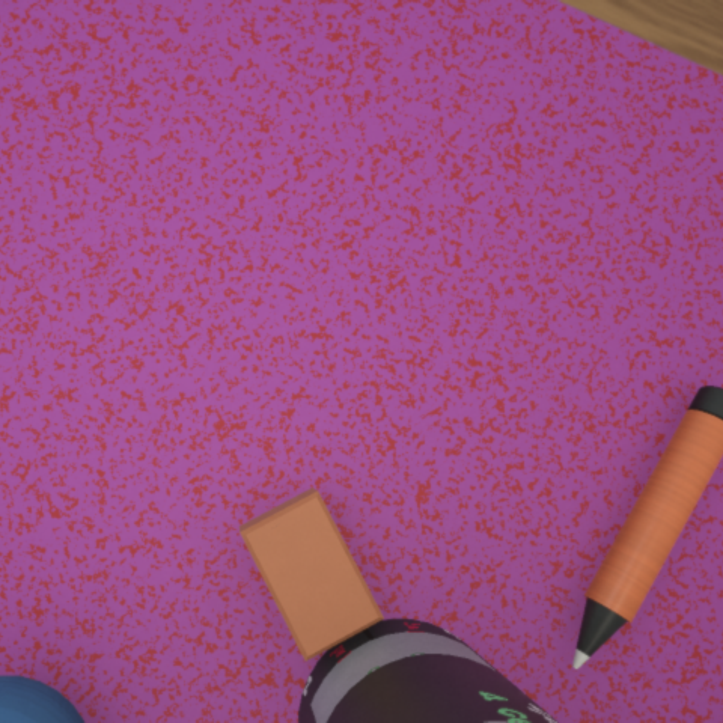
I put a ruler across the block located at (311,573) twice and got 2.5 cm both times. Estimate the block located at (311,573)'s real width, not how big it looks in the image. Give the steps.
Actual size ≈ 2.5 cm (from the question)
There's nothing to calculate: the width is 2.5 cm.
